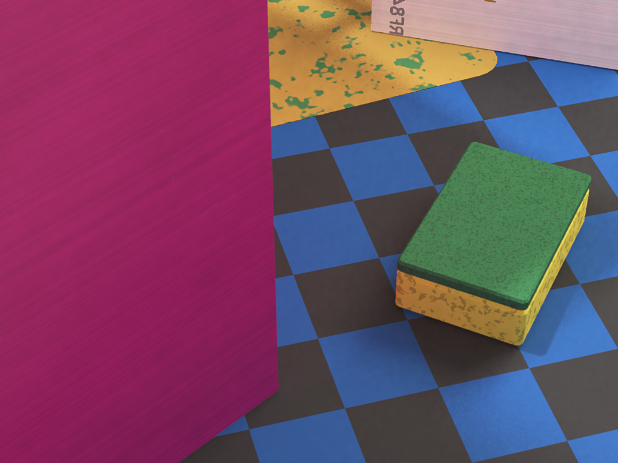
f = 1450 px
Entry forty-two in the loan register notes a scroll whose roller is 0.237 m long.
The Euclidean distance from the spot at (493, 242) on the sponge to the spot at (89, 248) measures 0.209 m.
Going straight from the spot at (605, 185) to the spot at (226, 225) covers 0.24 m.
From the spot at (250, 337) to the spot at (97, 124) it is 0.145 m.
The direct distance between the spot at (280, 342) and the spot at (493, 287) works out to 0.09 m.
